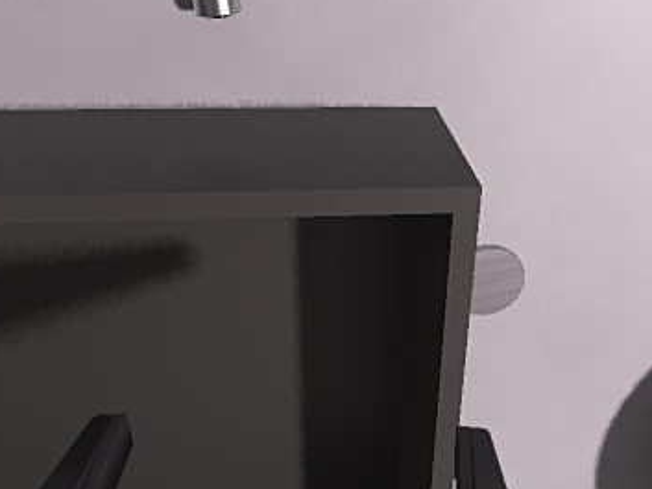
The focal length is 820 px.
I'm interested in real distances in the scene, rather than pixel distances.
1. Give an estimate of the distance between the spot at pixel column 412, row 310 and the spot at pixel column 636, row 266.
Looks like 2.4 in.
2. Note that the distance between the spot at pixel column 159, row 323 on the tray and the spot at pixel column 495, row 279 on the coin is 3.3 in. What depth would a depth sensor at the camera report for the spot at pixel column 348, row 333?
8.2 in.
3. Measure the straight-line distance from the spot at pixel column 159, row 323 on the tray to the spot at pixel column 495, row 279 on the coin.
3.3 in, going by the figure you gave.
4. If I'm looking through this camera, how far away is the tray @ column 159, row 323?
8 in from the camera.
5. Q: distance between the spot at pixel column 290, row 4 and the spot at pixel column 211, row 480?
5.1 in
